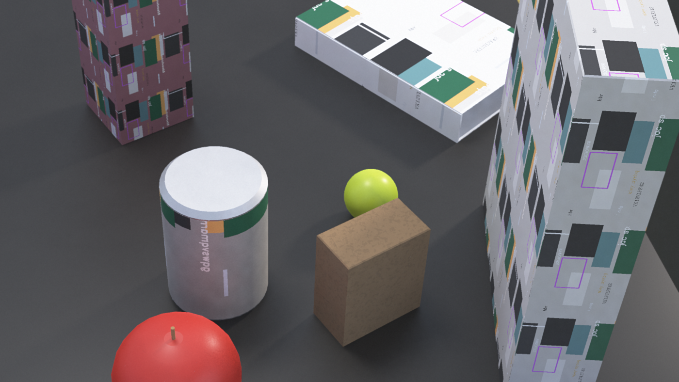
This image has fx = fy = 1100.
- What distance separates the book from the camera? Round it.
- About 99 cm.
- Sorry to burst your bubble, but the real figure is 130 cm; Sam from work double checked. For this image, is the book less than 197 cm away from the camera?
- Yes.
